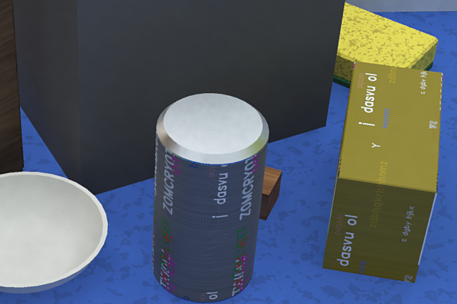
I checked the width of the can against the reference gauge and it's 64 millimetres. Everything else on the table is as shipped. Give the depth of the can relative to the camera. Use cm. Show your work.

Actual size: about 6.4 cm, as given
Edges: (154, 194), (260, 201)
Size in pixels = sqrt((260 - 154)^2 + (201 - 194)^2) = 106 px
Focal length: about 1180 px
Depth = focal length * actual size / size in pixels = 1180 * 6.4 / 106 = 71.2 cm
